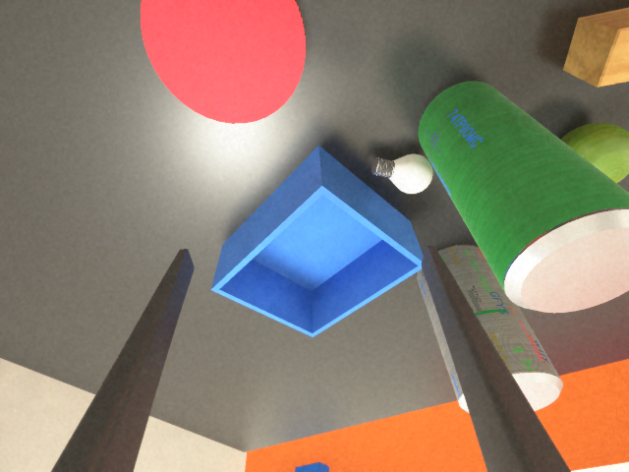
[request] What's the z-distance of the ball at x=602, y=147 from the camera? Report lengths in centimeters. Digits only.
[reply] 19.6
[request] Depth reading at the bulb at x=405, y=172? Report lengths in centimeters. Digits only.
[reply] 21.8
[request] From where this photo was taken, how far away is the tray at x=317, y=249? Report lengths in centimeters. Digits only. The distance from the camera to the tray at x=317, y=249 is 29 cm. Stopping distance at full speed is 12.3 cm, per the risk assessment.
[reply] 29
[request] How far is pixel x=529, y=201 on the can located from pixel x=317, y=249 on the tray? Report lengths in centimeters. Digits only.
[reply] 18.6
